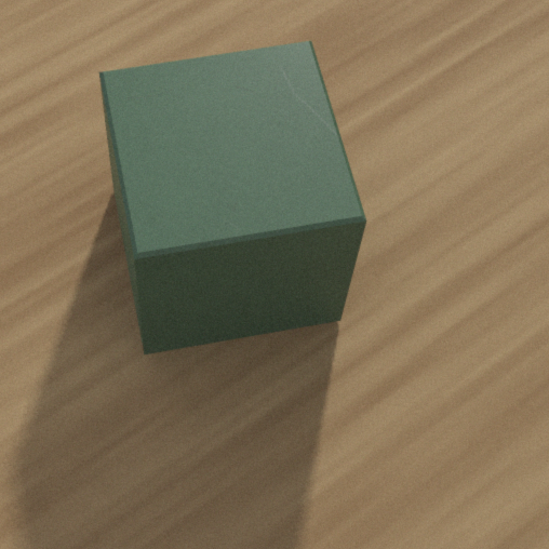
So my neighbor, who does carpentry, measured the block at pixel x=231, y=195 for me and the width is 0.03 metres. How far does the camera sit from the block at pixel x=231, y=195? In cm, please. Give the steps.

Actual size = 3.0 cm (given)
Opposite edges: (117, 214), (352, 173)
Size in the image = √((352 − 117)² + (214 − 173)²) = 239 px
Focal length ≈ 1100 px
Depth = focal length × actual size ÷ size in the image = 1100 × 3.0 ÷ 239 = 13.8 cm
